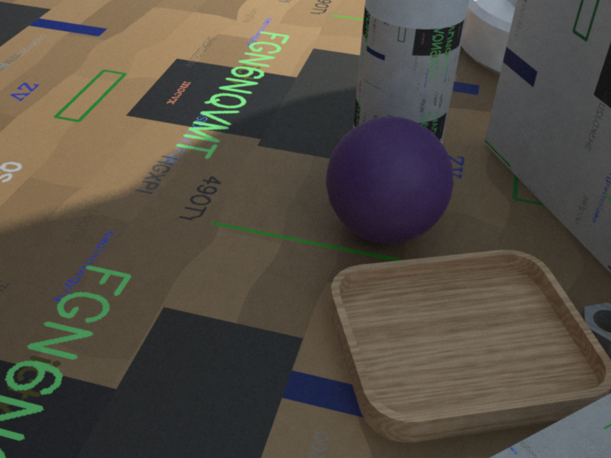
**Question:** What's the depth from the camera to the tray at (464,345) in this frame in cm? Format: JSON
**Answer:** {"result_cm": 28.9}

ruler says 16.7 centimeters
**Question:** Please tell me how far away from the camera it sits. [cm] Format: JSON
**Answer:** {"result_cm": 16.7}

